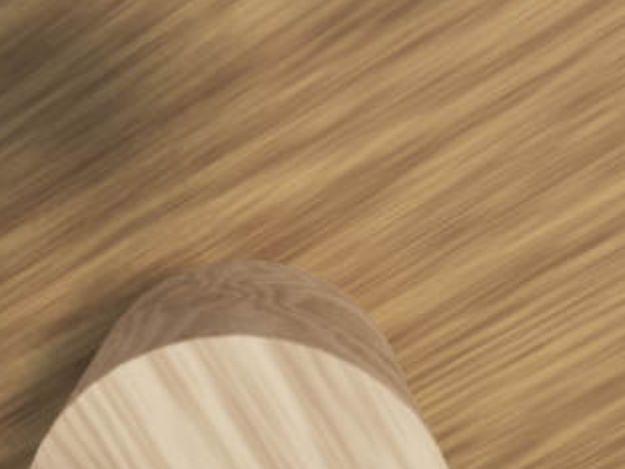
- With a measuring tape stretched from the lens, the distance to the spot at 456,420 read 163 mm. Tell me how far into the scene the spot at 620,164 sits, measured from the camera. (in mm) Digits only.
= 157
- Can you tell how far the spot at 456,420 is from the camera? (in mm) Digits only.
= 163
